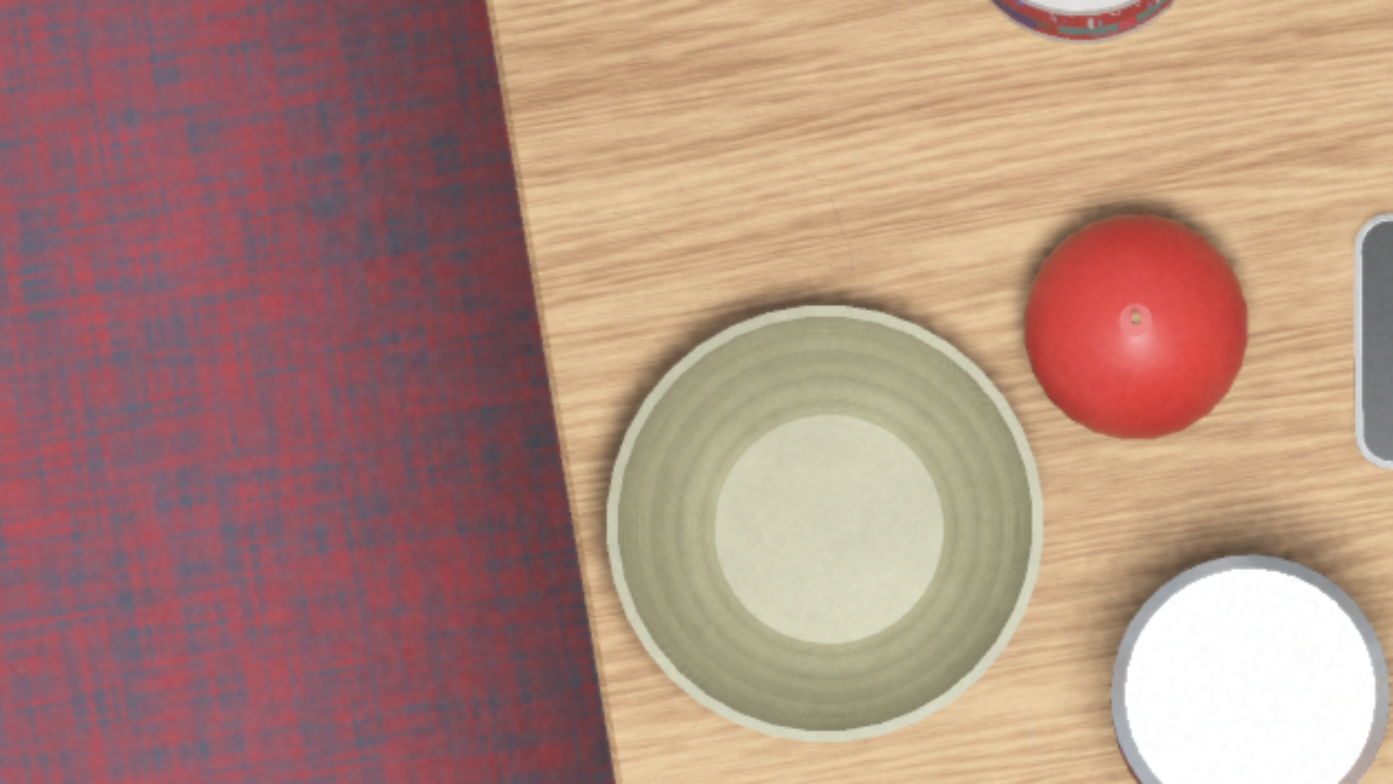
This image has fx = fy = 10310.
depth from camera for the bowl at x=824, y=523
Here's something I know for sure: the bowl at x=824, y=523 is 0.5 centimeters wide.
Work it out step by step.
0.5 centimeters can't be right, so I'll go by the picture.
True size ≈ 11.8 cm
Opposite edges: (607, 523), (1041, 523)
Size in the image = 1041 - 607 = 434 px
Distance from the camera = focal length · true size / size in the image = 10310 · 11.8 / 434 = 280.3 cm
